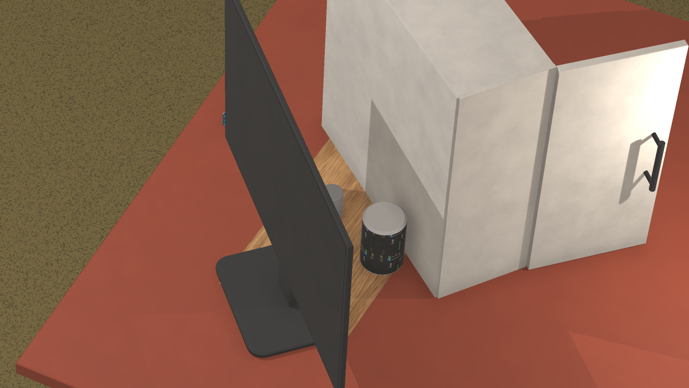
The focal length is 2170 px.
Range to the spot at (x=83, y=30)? 519 centimeters.
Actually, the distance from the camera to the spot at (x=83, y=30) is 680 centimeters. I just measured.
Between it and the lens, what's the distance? 680 centimeters.
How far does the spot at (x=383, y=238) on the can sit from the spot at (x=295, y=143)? 51 centimeters.
